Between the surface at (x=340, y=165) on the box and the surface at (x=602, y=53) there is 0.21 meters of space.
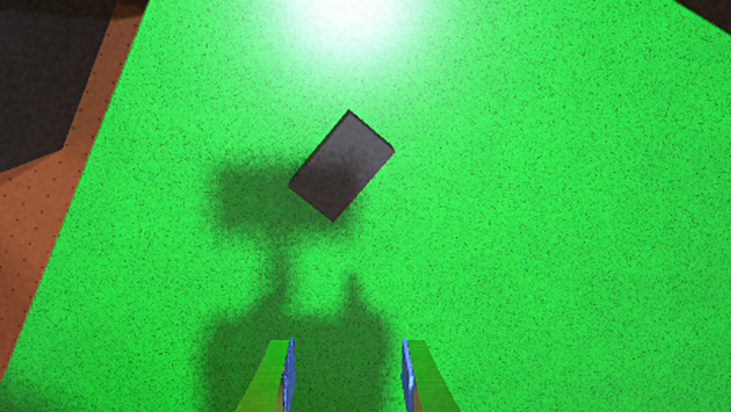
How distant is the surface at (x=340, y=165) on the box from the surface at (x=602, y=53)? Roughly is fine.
0.21 meters
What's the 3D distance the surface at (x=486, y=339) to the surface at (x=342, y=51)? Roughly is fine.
0.27 meters
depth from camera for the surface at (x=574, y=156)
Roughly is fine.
0.41 meters
